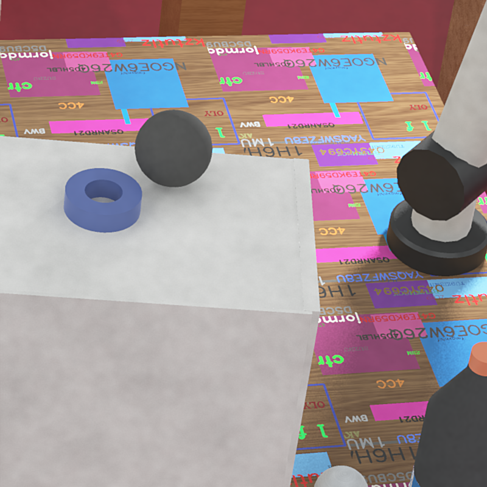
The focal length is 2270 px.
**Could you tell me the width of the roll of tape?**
~6 centimeters

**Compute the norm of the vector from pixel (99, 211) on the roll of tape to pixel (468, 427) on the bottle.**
~42 centimeters

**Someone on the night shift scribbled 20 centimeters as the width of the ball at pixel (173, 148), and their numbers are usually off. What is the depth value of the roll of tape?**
~189 centimeters

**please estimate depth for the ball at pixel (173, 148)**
~192 centimeters

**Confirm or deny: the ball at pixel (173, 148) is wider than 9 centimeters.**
no

